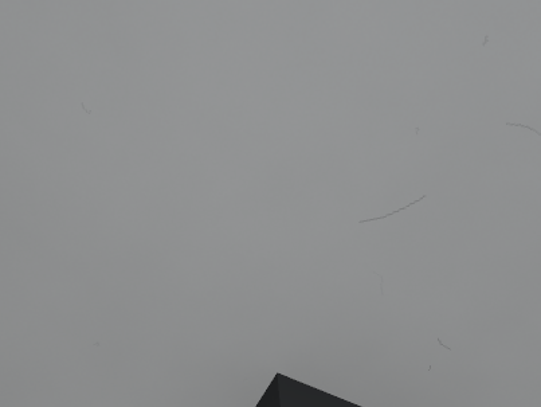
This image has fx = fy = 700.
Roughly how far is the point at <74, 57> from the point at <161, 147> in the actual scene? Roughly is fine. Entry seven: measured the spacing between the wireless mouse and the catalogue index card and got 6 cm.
Approximately 3 cm.

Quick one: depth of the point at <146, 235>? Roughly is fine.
Approximately 20 cm.

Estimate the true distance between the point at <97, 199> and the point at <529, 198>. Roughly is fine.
Approximately 12 cm.

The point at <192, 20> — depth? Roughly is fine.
Approximately 18 cm.

